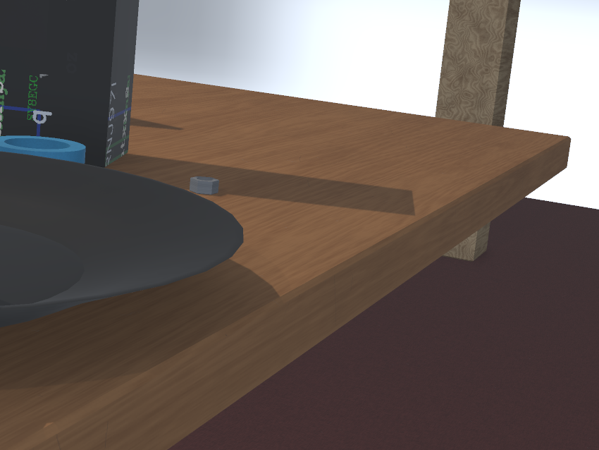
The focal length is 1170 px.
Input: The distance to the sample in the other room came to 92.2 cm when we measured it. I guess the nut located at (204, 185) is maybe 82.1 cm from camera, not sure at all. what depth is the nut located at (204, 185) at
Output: 59.8 cm.
